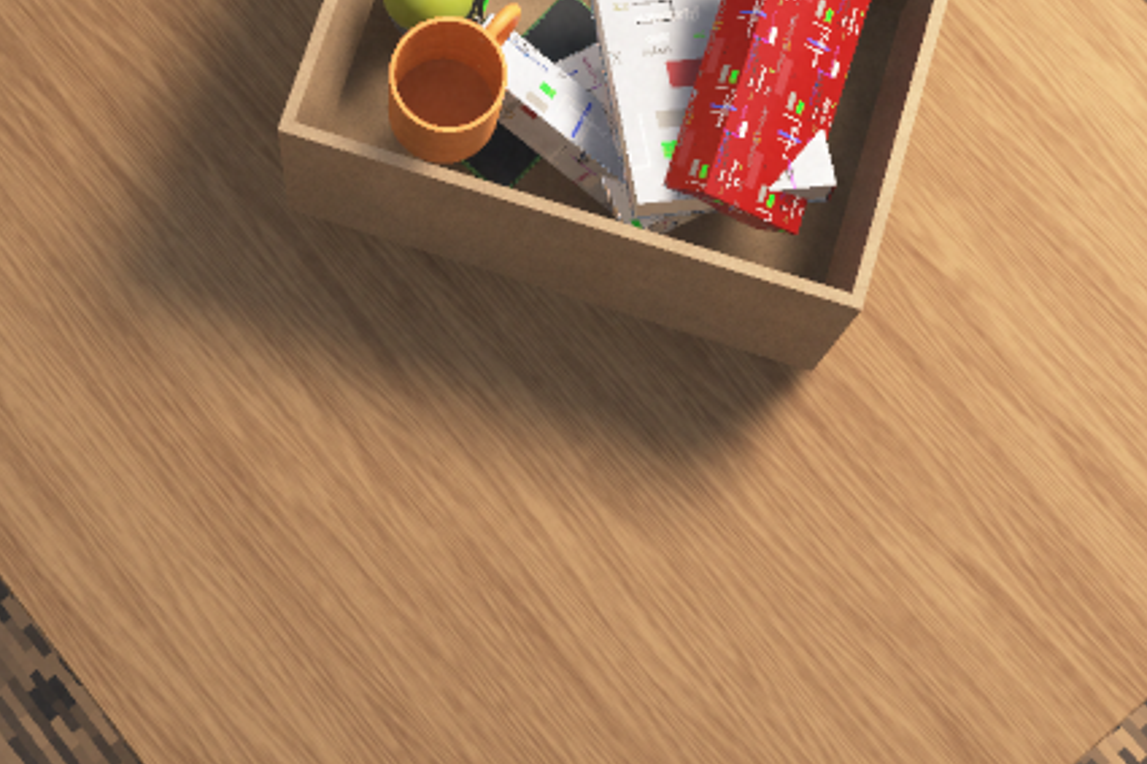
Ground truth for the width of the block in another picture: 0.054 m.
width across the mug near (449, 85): 0.08 m
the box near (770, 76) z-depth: 1.45 m
